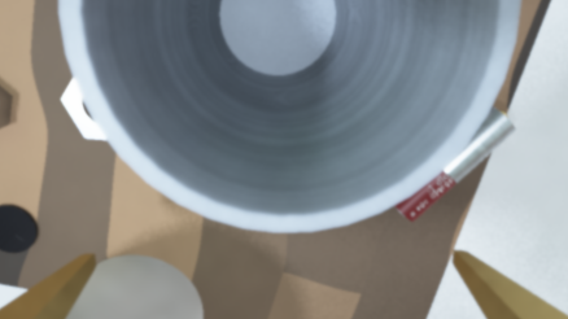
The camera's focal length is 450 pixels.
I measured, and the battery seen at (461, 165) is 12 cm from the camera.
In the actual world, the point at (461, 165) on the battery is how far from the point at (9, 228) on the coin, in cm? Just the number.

13

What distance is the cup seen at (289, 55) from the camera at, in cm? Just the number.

11.7

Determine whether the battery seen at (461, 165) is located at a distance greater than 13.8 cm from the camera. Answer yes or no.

no

